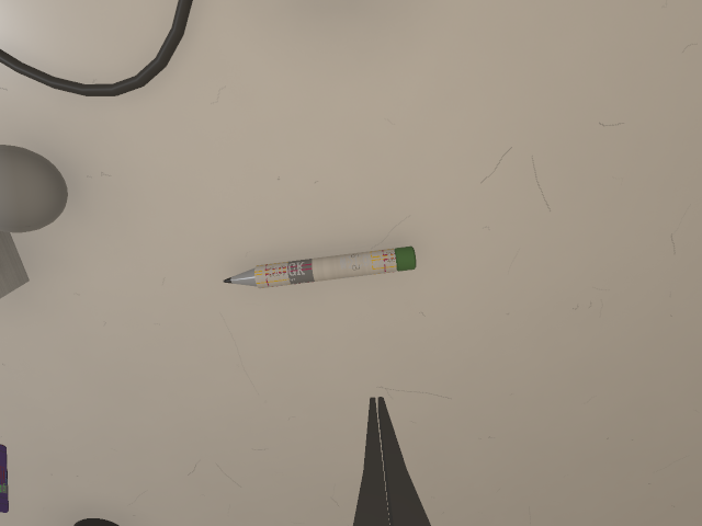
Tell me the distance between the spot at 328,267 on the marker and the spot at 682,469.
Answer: 33.4cm
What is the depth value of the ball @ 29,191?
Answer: 16.1cm
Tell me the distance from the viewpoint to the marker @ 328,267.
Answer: 20cm
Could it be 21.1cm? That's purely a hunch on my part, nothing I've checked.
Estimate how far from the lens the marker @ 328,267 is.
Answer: 20cm
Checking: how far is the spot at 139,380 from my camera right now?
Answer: 24.8cm
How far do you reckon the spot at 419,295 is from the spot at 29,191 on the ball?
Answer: 19.8cm
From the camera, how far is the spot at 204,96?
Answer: 17.4cm
